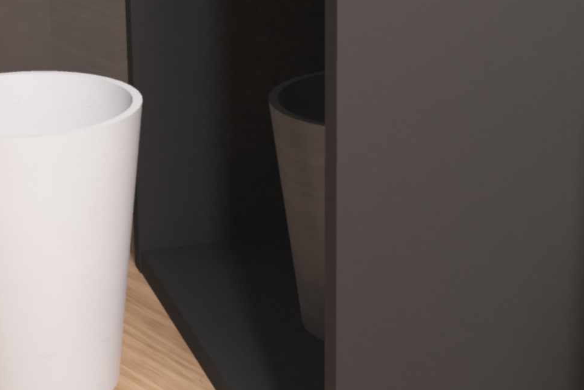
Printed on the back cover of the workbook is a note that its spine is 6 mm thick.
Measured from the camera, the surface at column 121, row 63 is 3772 mm away.
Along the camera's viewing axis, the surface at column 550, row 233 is 487 mm out.
